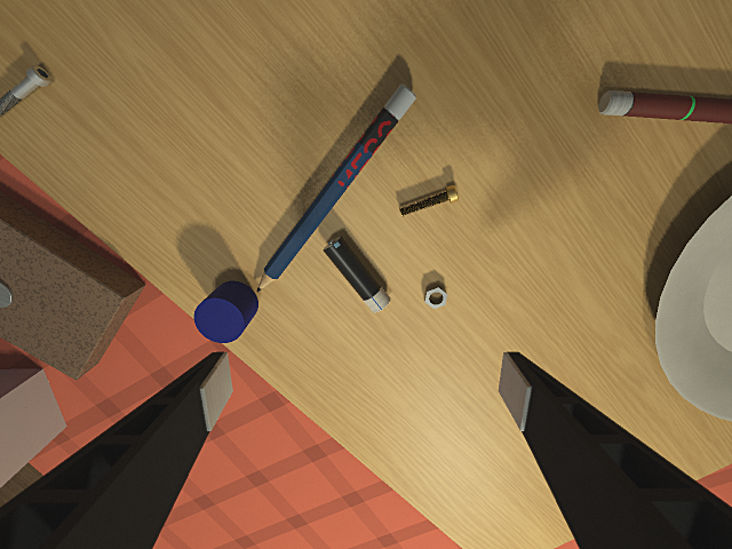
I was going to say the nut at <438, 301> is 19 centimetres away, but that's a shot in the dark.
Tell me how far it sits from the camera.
23 centimetres

